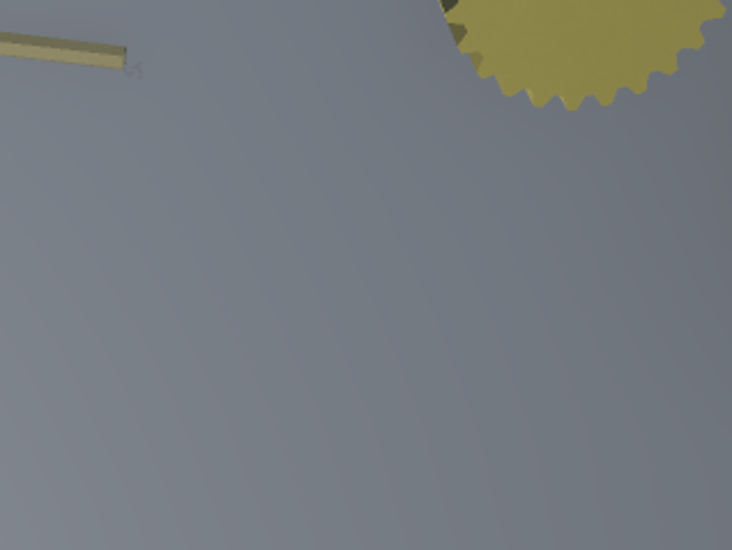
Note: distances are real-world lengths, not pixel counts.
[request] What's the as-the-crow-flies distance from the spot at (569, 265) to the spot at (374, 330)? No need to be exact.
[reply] Around 3 cm
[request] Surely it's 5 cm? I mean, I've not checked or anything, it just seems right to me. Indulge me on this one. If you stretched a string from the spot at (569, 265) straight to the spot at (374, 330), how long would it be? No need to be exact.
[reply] Around 3 cm
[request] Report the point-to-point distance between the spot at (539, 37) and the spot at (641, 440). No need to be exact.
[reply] Around 8 cm
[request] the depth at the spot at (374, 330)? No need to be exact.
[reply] Around 21 cm
